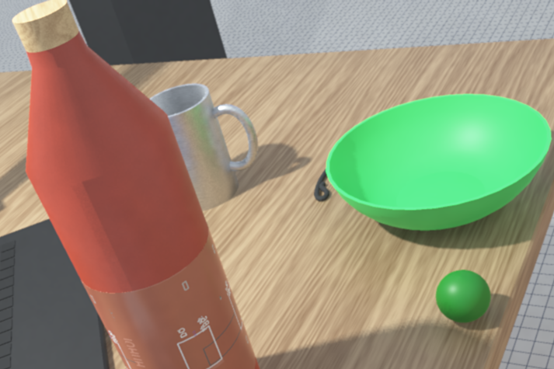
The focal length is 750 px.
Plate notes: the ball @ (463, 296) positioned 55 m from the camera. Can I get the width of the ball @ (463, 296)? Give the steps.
55 m can't be right, so I'll go by the picture.
Depth ≈ 54.9 cm
Edge pixels: (444, 277), (482, 315)
Span in the image = √((482 − 444)² + (315 − 277)²) = 54 px
True span = depth × span in the image / focal length = 54.9 × 54 / 750 = 4.0 cm
